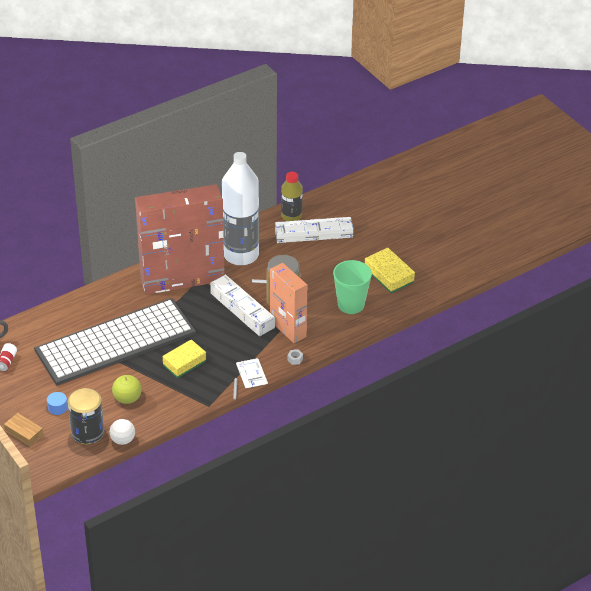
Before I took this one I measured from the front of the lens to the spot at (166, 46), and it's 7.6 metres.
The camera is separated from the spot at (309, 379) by 6.18 metres.
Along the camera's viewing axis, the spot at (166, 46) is 7.6 metres out.
